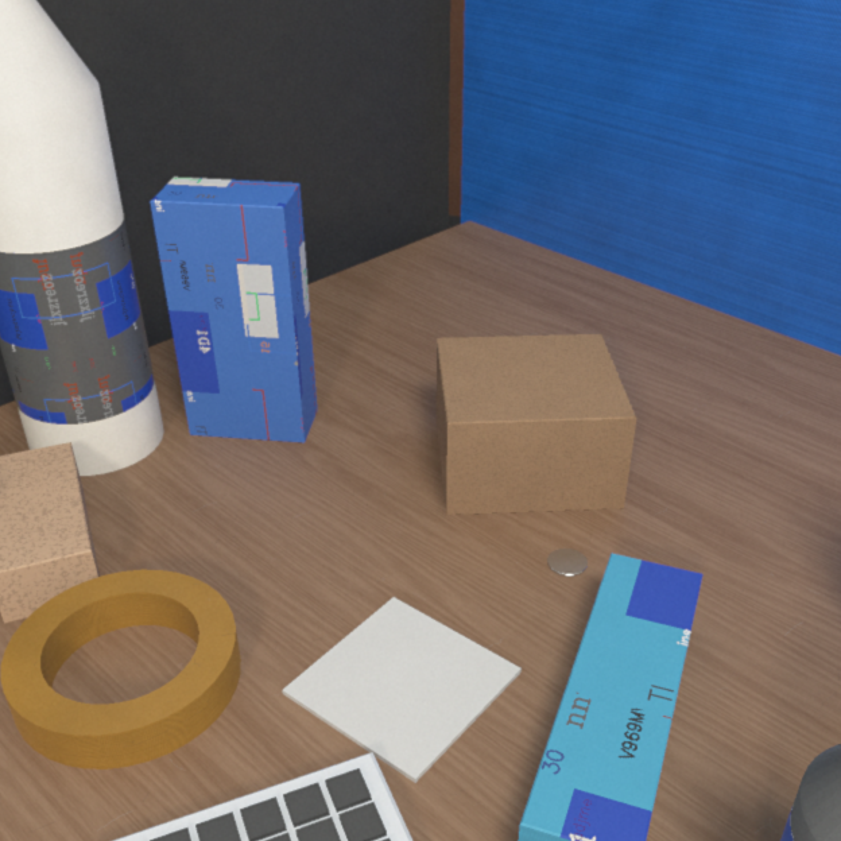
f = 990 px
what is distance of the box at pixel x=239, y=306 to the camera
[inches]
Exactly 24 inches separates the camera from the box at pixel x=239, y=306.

24

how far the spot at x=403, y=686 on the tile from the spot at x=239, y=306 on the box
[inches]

10.4

